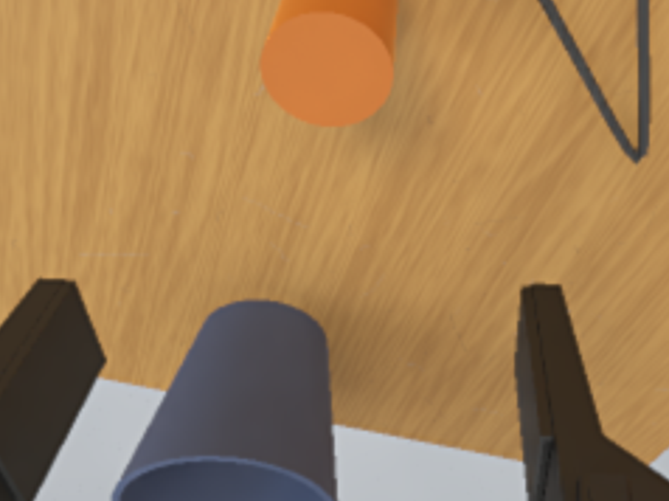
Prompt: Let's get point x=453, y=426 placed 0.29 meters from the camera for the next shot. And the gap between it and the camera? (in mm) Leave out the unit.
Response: 400

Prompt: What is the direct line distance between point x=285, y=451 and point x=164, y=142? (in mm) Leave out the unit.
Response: 126

